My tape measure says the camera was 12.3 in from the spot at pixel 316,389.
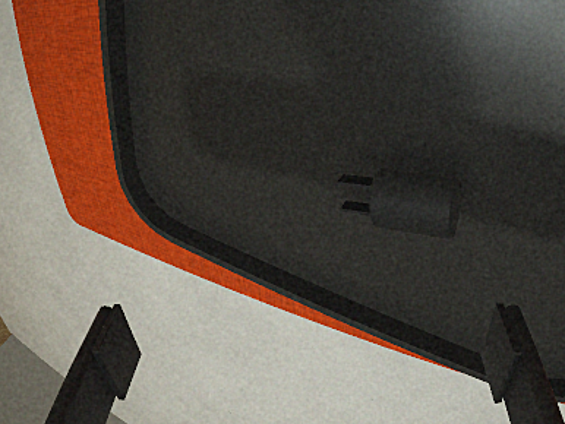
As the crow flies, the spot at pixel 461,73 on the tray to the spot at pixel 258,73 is 3.3 in.
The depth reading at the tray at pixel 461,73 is 5.6 in.
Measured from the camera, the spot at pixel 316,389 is 12.3 in away.
